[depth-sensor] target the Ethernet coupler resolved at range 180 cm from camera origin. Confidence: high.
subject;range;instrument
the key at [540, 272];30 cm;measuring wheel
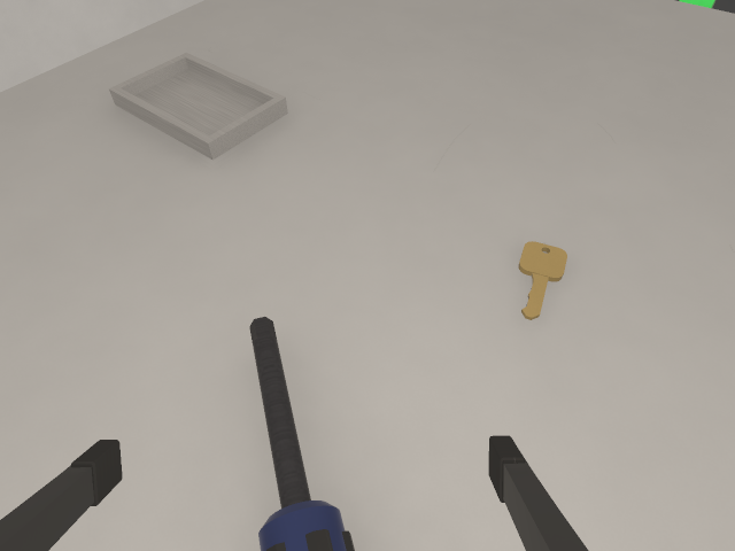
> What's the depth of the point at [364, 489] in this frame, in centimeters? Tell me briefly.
Depth: 22.4 cm.
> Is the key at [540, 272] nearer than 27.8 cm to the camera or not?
No.
